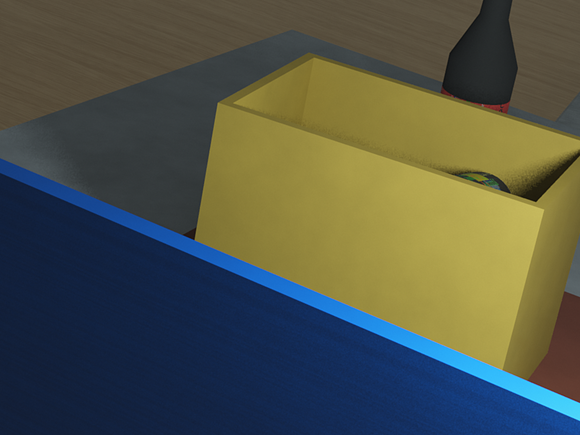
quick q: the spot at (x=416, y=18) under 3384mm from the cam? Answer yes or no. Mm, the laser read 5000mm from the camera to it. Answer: No
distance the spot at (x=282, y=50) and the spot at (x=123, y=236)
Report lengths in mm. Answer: Straight line: 1251mm.
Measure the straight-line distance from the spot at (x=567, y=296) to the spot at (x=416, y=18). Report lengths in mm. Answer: 3309mm
